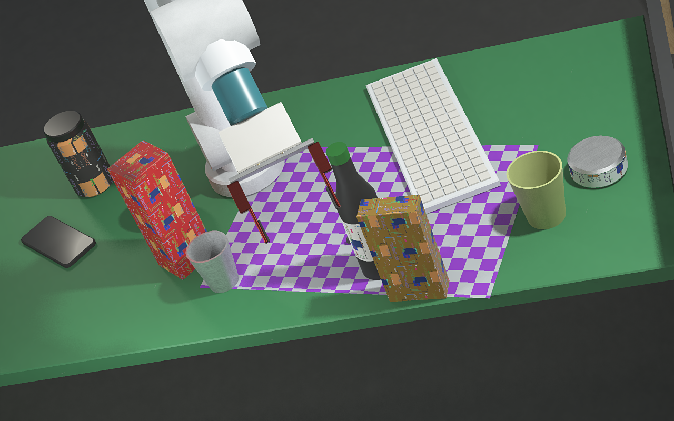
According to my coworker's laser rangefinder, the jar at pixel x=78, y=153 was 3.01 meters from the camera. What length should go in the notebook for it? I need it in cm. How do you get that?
Depth ≈ 301.0 cm (as stated)
Opposite edges: (57, 114), (100, 194)
Apparent span = √((100 - 57)² + (194 - 114)²) = 91 px
Focal length ≈ 1380 px
Physical span = depth × apparent span / focal length = 301.0 × 91 / 1380 = 19.8 cm
